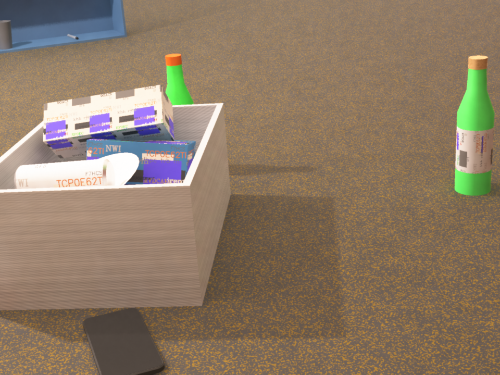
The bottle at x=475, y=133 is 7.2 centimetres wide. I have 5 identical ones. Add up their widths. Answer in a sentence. That comes to 36 centimetres.
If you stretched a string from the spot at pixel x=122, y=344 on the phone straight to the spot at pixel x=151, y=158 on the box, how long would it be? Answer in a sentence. Taking depth into account, the spot at pixel x=122, y=344 on the phone and the spot at pixel x=151, y=158 on the box are 45 centimetres apart.
